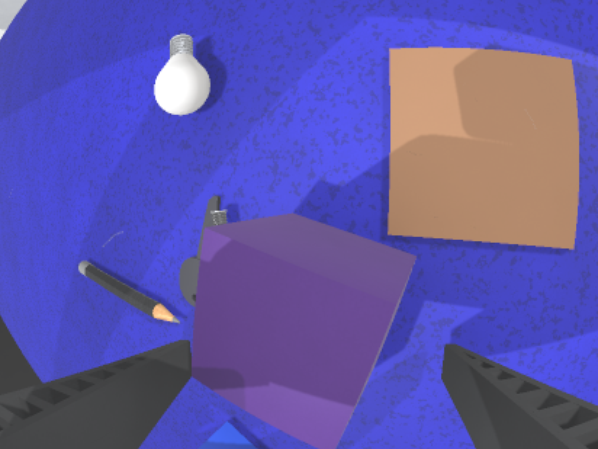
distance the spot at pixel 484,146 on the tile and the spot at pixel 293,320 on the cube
8.3 cm

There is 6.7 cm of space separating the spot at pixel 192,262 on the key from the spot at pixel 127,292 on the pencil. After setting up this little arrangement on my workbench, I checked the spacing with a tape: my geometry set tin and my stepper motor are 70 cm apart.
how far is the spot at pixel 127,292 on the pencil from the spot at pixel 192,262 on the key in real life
6.7 cm

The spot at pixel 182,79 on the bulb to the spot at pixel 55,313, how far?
33.1 cm

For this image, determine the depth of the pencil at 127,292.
18.1 cm

